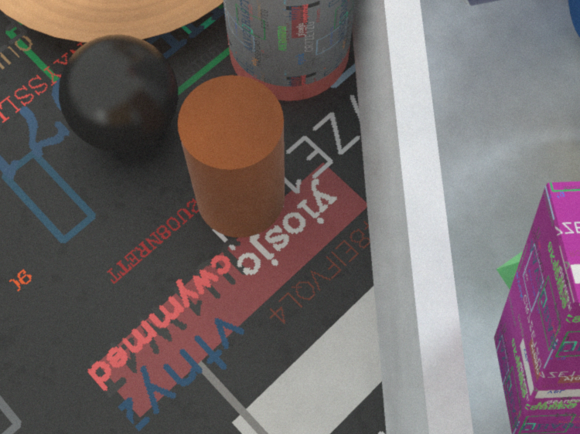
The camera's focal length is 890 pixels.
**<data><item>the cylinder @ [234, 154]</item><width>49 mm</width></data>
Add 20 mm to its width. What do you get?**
69 mm

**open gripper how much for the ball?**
Approximately 65 mm

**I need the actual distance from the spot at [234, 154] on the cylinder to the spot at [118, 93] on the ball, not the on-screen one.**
Approximately 89 mm

